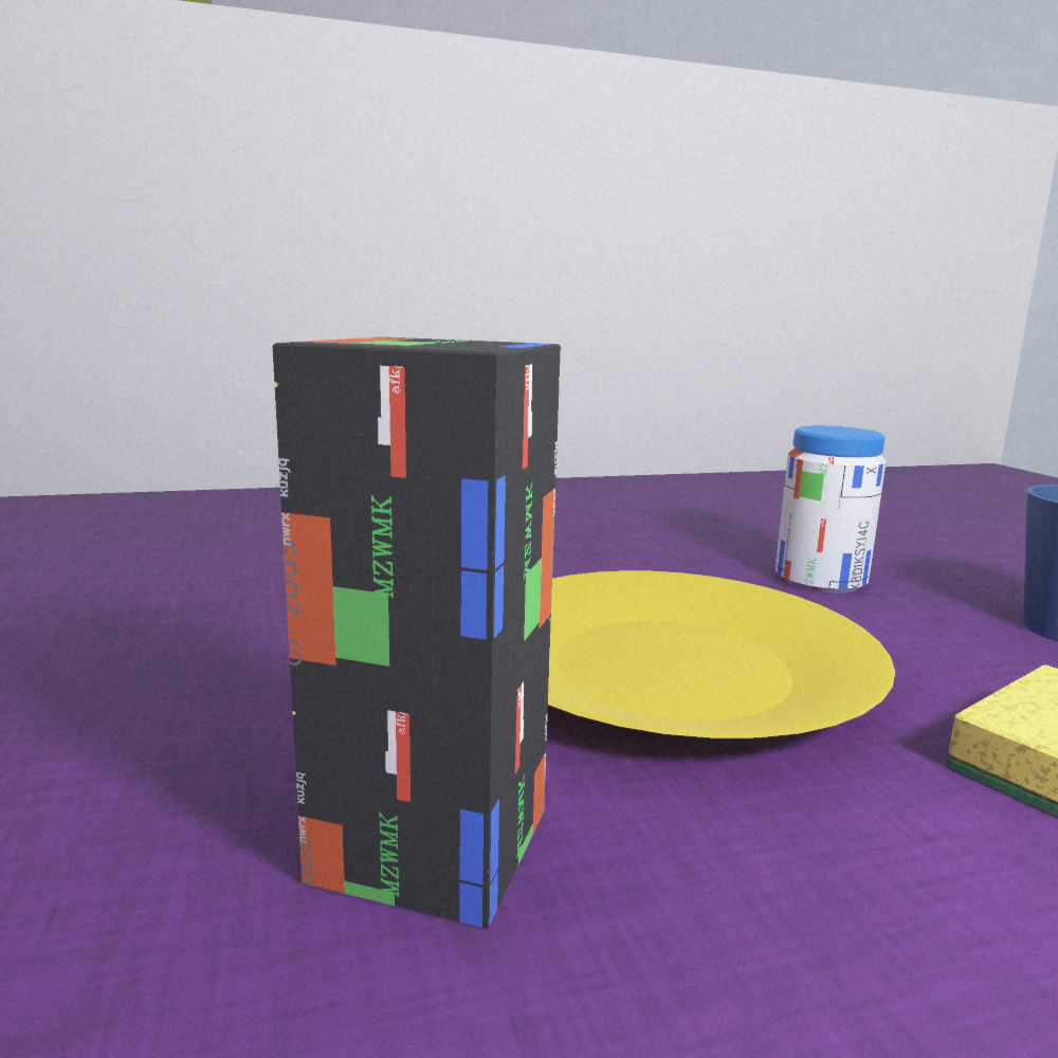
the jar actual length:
12.5 cm
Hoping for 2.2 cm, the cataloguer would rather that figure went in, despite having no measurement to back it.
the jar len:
12.5 cm
